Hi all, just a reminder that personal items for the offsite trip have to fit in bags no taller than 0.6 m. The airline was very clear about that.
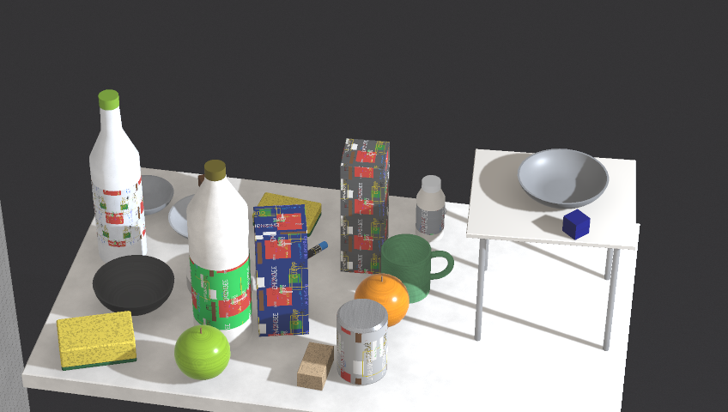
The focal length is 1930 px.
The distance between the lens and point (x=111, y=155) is 2.9 m.
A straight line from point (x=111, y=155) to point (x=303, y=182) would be 1.4 m long.
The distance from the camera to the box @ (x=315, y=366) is 2.8 m.
